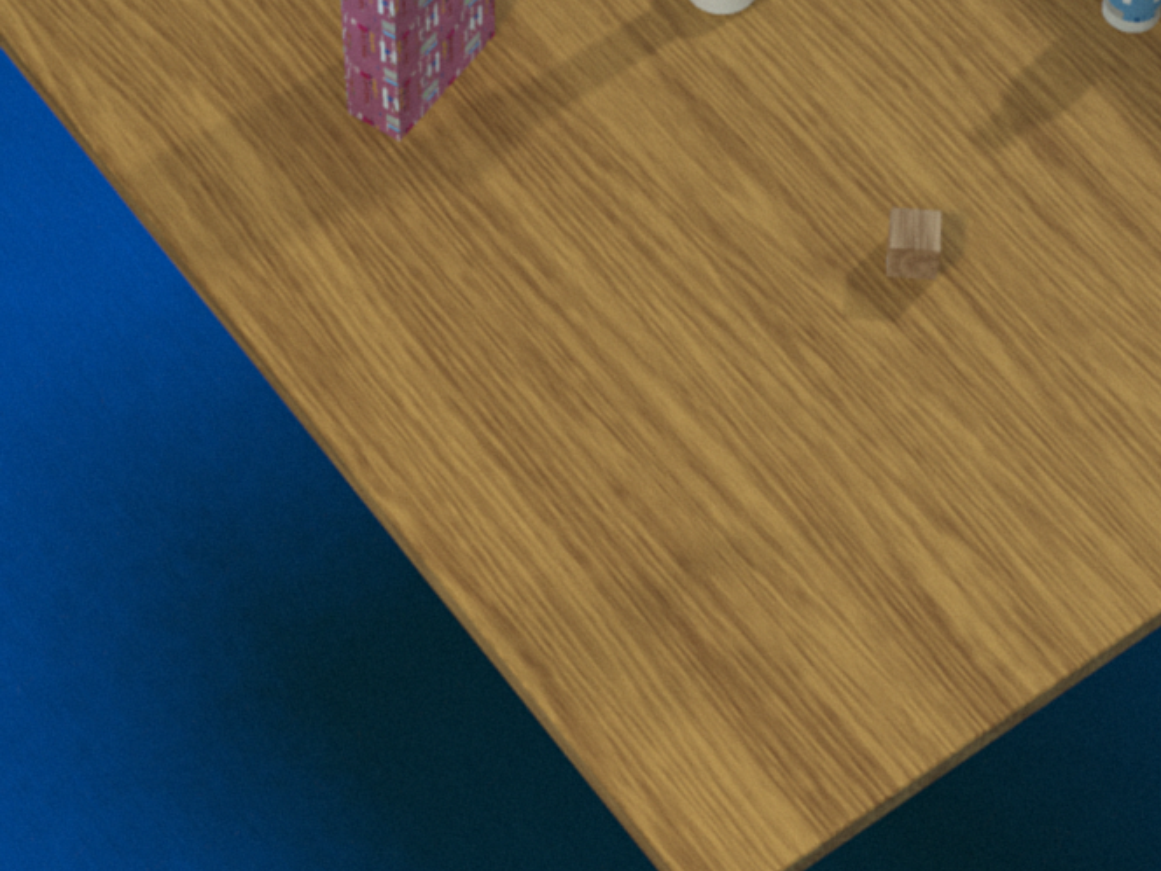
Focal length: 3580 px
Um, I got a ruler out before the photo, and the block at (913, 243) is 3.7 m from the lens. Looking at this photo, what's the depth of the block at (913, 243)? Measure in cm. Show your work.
Distance from the camera = 370.0 cm (from the question)
No estimate is needed, so the answer is 370.0 cm.
